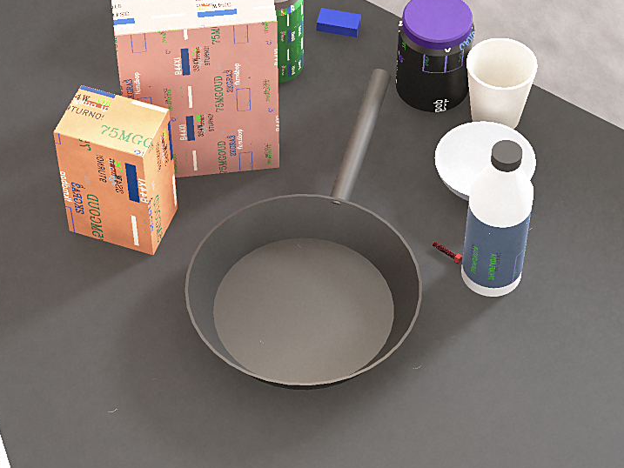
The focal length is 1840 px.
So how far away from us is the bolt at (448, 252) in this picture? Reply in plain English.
The depth is 1.94 metres.
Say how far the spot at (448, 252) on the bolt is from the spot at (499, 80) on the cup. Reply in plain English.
Around 0.24 metres, point to point.
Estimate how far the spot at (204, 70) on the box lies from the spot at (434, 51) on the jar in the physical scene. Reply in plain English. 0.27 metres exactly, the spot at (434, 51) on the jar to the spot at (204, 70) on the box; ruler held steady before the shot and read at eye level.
The stated value is 0.27 metres.
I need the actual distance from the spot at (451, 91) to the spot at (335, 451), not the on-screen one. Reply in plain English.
It comes to 0.47 metres.
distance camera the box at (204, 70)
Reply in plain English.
That's 1.9 metres.
